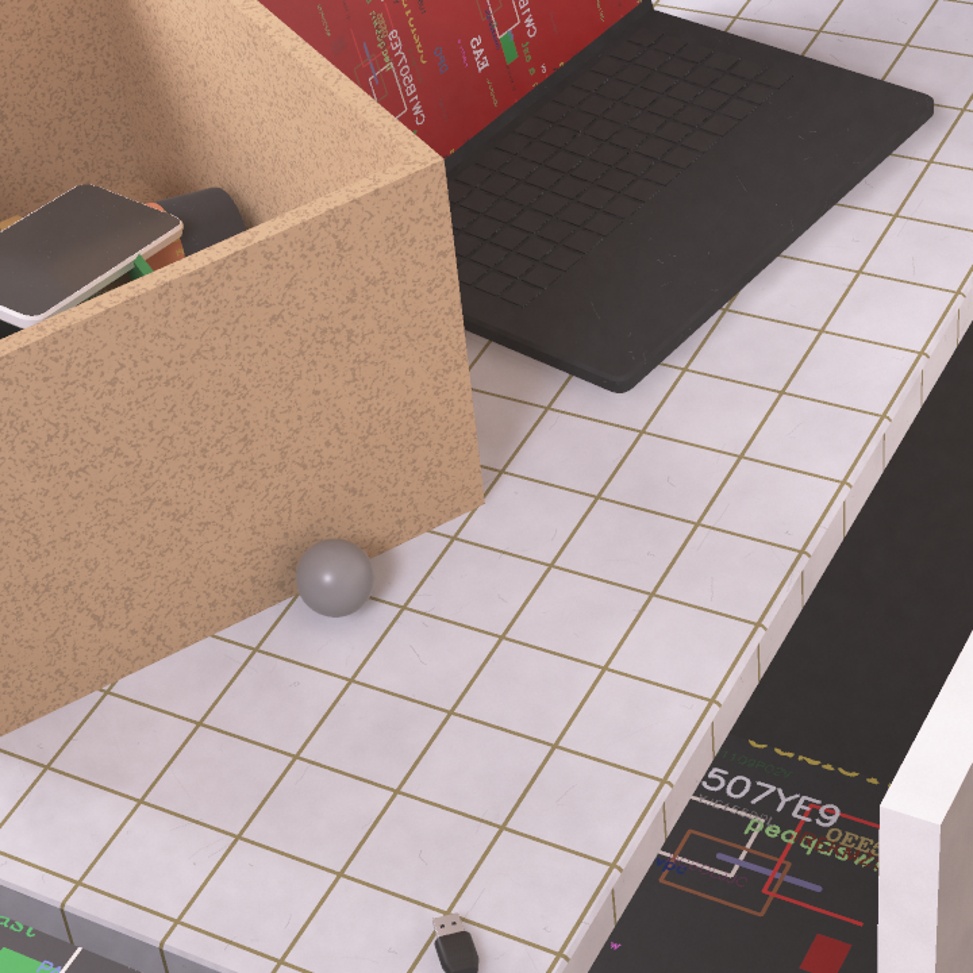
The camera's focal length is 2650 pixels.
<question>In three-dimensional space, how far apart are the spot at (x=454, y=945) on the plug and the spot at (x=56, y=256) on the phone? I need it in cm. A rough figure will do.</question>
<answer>44 centimetres</answer>
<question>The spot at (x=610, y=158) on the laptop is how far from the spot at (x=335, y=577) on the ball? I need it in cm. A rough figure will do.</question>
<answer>40 centimetres</answer>
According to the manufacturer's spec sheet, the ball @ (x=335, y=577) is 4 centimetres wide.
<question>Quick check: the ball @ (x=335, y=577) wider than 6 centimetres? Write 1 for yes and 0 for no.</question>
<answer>0</answer>
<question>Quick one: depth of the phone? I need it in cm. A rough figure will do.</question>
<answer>147 centimetres</answer>
